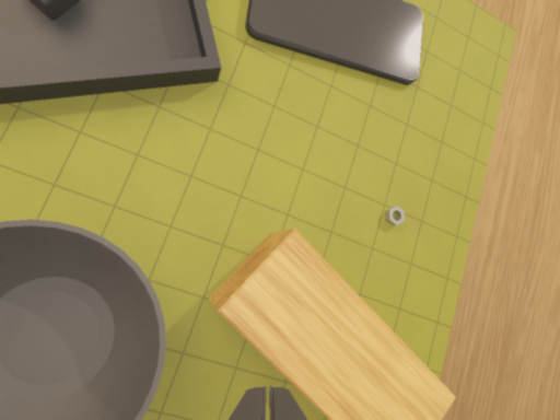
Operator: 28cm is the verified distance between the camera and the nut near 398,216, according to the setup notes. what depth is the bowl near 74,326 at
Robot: ~21cm
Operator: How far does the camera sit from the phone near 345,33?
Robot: ~28cm
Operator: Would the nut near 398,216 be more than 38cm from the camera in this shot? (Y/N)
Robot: N
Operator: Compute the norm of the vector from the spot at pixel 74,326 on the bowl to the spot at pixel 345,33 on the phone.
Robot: ~28cm
